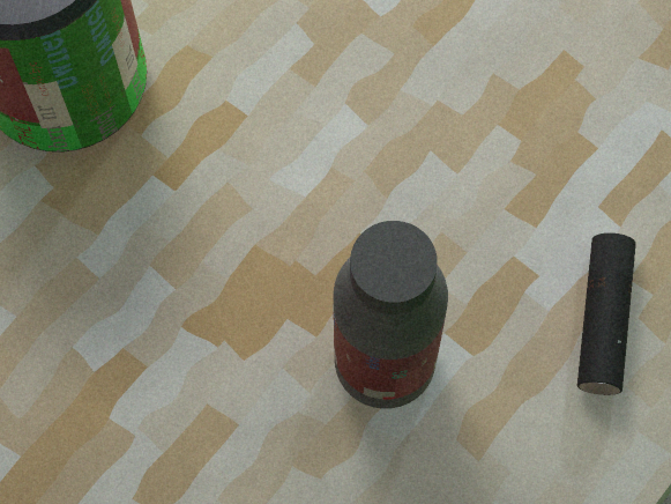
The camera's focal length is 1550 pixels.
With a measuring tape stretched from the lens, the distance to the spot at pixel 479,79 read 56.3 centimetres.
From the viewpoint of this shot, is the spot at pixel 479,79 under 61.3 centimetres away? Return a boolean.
true
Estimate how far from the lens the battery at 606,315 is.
It's 51.6 centimetres away.
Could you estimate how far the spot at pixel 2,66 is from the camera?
49 centimetres.
